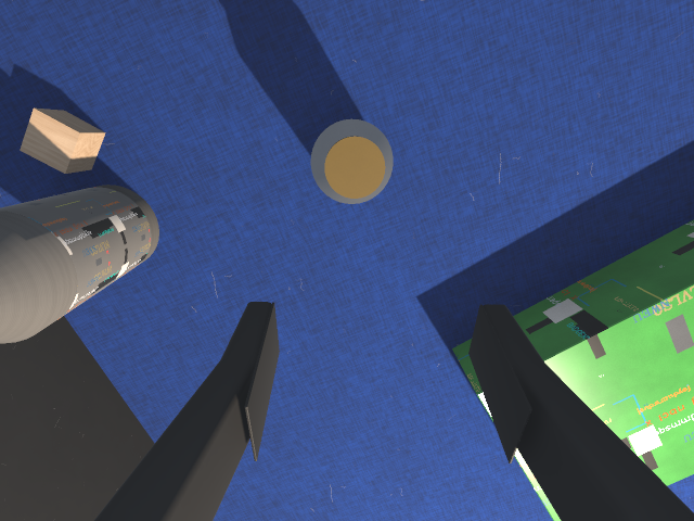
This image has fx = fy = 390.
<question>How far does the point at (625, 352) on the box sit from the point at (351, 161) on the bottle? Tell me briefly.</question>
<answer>Estimated: 25.1 centimetres.</answer>
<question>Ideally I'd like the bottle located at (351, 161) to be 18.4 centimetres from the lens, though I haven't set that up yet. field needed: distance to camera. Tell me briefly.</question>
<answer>Approximately 19.3 centimetres.</answer>
